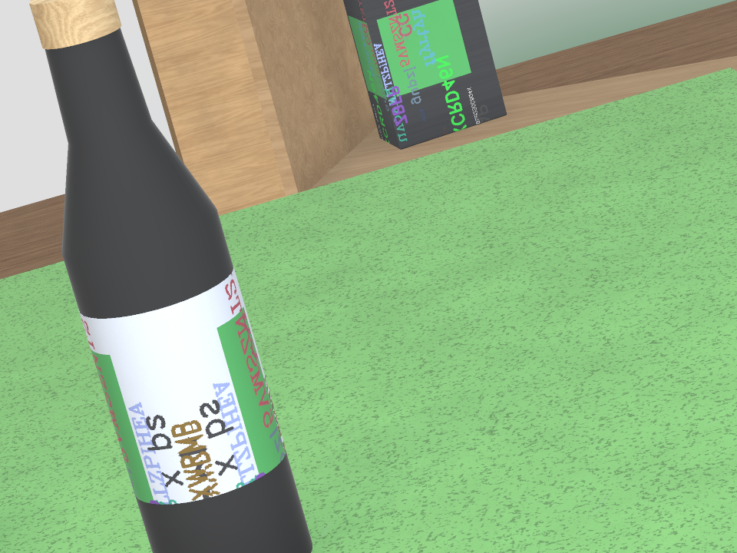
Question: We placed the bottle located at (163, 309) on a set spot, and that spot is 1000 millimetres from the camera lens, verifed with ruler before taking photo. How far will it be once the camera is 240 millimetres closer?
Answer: 760 millimetres.

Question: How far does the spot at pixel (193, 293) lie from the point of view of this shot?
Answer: Around 1003 millimetres.

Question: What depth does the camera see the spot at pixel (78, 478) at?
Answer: Around 1209 millimetres.

